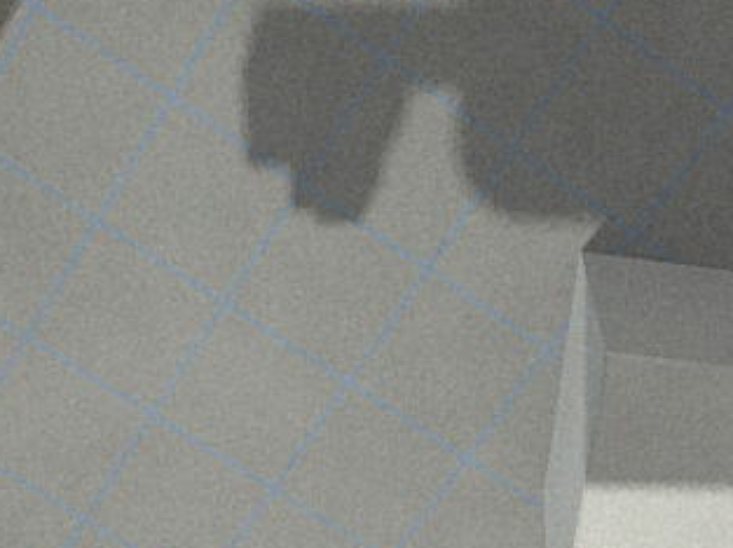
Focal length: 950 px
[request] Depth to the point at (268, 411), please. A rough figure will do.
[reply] 24 cm
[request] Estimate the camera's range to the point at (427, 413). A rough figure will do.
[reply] 24 cm
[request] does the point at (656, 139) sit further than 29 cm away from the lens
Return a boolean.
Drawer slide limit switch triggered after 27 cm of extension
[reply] false
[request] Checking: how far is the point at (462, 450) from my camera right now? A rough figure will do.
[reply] 24 cm
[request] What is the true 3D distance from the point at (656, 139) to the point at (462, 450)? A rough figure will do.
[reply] 9 cm
